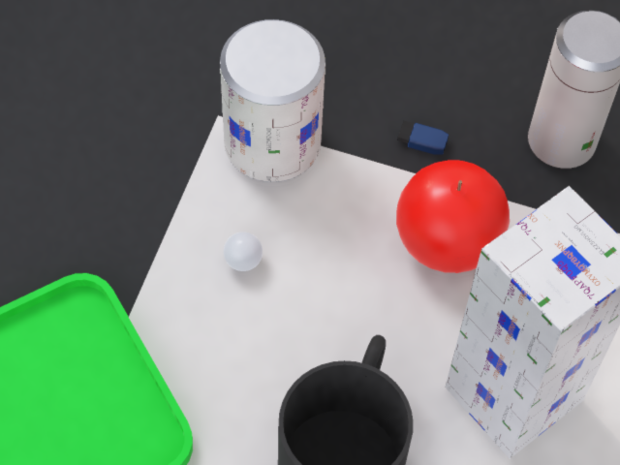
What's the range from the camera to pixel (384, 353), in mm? 973
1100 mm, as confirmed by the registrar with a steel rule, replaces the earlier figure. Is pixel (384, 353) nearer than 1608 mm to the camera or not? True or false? true
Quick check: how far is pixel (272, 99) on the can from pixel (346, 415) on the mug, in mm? 253
